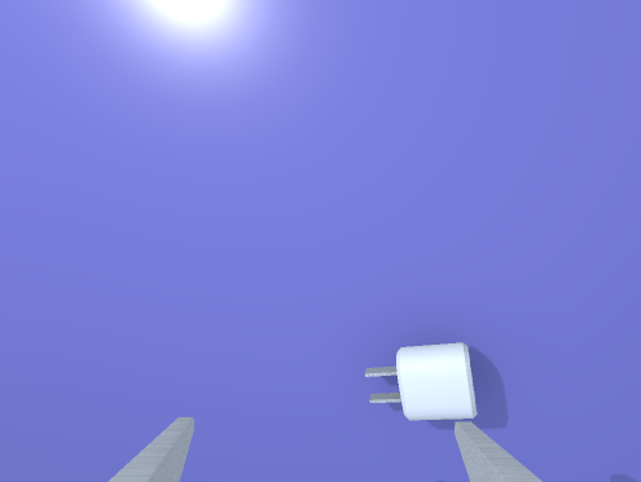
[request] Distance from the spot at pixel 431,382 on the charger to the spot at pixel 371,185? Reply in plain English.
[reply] It's about 8.7 cm.
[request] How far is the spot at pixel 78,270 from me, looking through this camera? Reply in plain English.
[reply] 26 cm or so.
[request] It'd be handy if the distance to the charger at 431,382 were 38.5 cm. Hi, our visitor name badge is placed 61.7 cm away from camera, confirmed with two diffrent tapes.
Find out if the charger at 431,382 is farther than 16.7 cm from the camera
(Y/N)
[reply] Y
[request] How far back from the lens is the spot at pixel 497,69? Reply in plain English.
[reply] The depth is 19.5 cm.
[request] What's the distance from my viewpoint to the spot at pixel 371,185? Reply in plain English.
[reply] Approximately 21.4 cm.
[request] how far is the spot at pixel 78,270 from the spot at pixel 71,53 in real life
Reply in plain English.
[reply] 11.1 cm or so.
